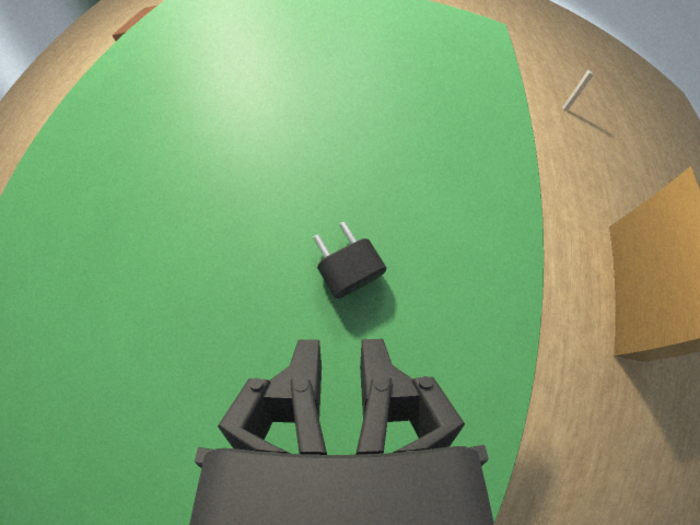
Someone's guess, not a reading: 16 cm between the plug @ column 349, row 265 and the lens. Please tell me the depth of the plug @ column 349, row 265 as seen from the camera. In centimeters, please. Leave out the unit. 18.2
